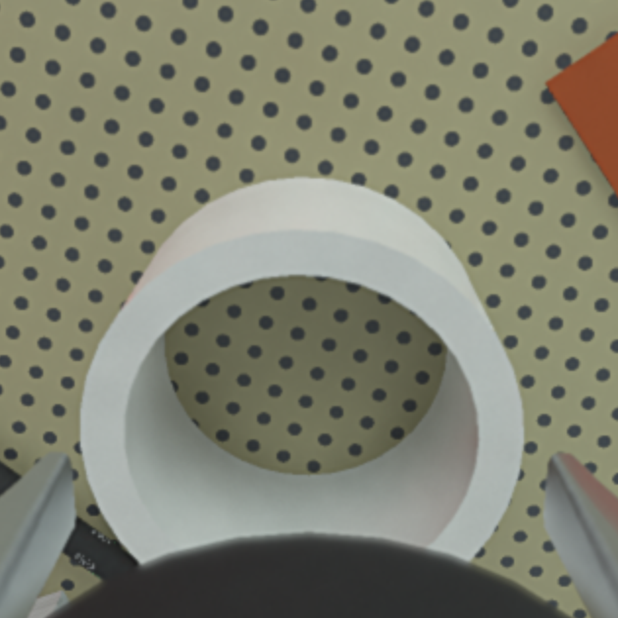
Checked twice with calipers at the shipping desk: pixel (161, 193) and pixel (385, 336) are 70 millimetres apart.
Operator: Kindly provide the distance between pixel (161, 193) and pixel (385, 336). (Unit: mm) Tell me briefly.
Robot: Based on your figure, 70mm.
